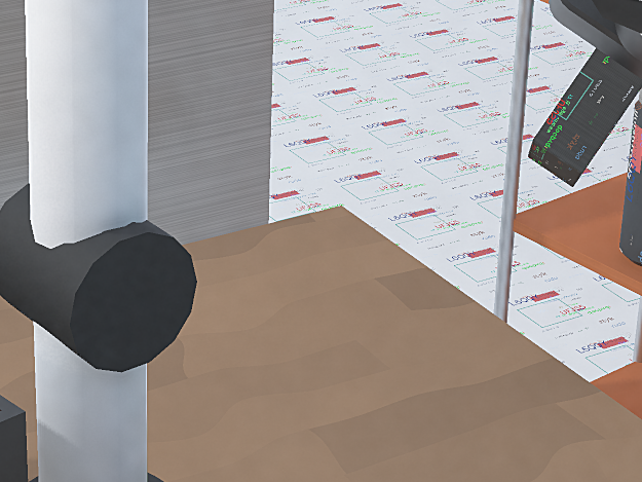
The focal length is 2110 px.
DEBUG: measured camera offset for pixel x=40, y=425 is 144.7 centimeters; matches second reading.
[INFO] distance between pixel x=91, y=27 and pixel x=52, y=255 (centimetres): 16
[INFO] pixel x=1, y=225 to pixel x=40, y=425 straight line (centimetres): 14.4
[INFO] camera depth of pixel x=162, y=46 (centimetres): 205.2
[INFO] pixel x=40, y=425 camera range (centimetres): 144.7
